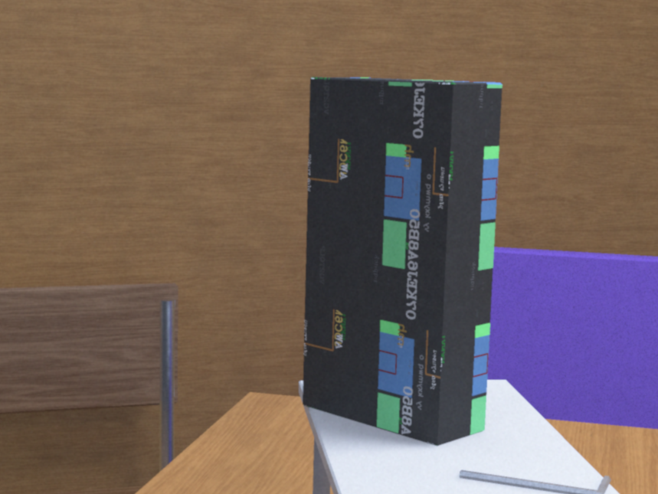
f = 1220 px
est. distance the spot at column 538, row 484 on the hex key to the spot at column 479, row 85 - 18.4 centimetres
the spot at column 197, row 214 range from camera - 248.3 centimetres
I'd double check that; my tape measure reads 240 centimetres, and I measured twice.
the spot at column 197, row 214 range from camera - 240 centimetres
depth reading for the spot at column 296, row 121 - 243.3 centimetres
